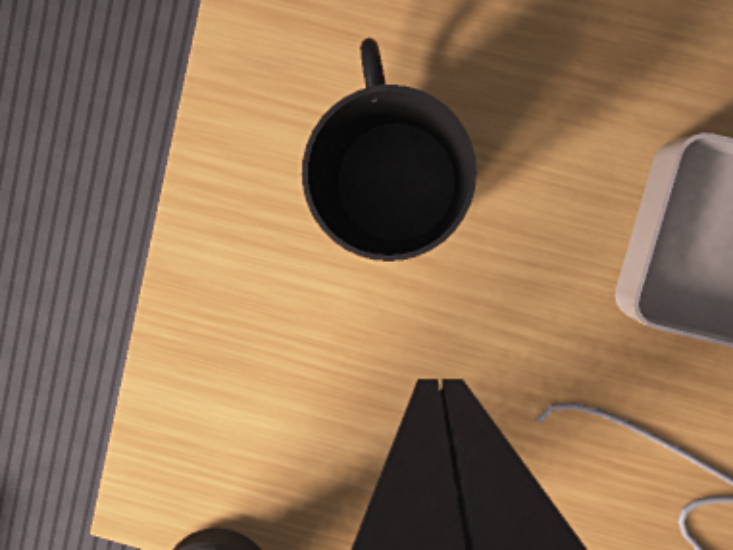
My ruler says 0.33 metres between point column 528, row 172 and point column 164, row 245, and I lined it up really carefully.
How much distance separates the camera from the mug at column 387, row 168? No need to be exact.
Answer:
Approximately 0.45 metres.
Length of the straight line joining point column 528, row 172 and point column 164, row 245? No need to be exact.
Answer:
0.33 metres.
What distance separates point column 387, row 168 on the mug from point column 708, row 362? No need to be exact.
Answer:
Approximately 0.33 metres.
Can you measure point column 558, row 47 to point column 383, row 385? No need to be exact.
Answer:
Approximately 0.33 metres.
